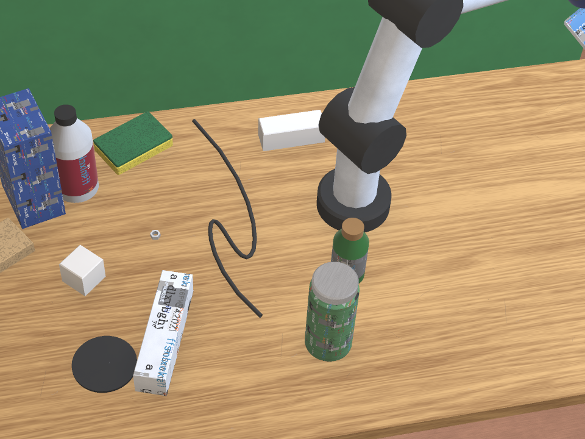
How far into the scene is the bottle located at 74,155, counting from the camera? 1.65 metres
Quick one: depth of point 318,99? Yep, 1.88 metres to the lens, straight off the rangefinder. 1.88 metres
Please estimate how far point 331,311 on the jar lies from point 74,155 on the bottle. 0.45 metres
